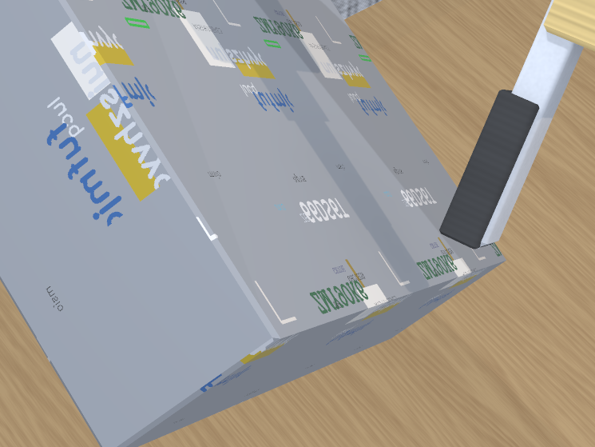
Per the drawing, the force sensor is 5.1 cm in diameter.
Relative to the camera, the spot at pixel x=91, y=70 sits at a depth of 23.9 cm.
